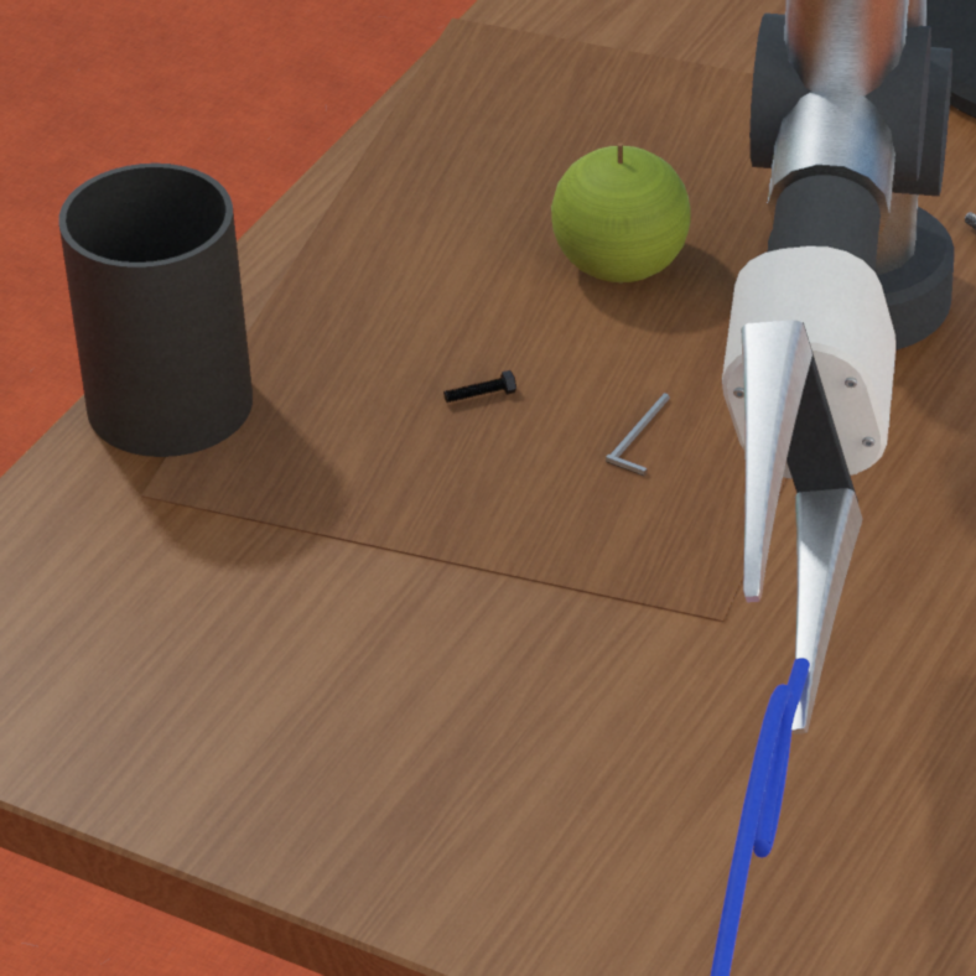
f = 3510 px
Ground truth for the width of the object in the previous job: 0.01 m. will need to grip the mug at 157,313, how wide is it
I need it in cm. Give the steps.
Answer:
Depth ≈ 151.2 cm
Endpoints: (73, 322), (242, 297)
Size in the image = sqrt((242 - 73)^2 + (322 - 297)^2) = 171 px
Actual size = depth * size in the image / focal length = 151.2 * 171 / 3510 = 7.4 cm
